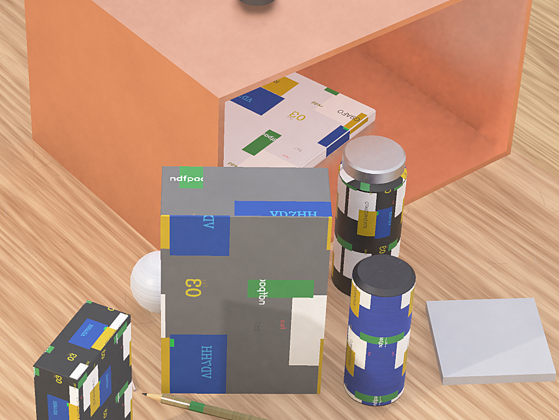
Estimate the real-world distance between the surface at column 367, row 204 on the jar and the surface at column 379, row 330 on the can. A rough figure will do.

~14 centimetres

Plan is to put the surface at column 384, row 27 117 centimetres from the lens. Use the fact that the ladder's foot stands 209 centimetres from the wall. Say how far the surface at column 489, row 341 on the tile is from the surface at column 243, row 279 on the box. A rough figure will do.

~26 centimetres

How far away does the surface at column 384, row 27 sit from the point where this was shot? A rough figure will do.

~165 centimetres

